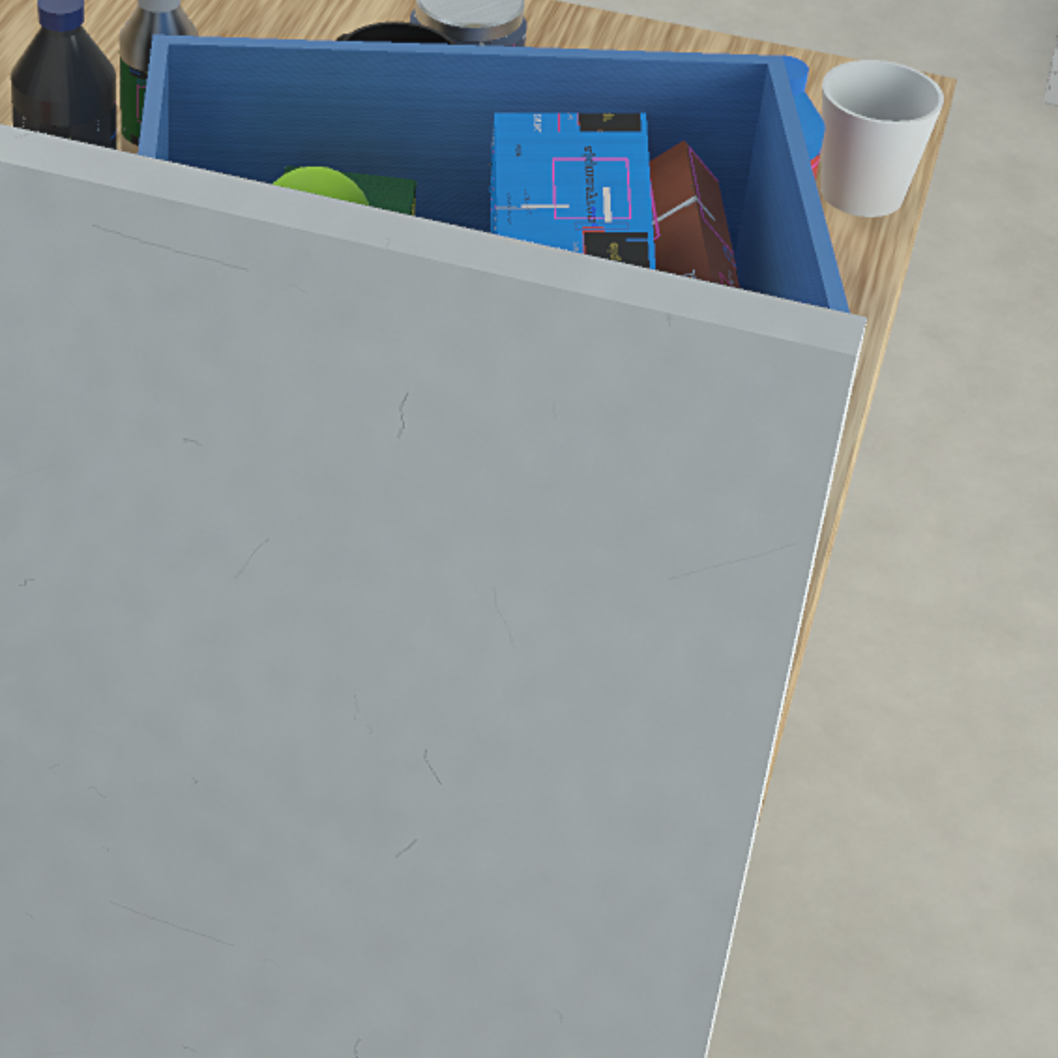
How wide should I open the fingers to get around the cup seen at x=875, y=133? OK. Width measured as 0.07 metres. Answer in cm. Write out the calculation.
True size = 7.0 cm (your figure)
No estimate is needed, so the answer is 7.0 cm.
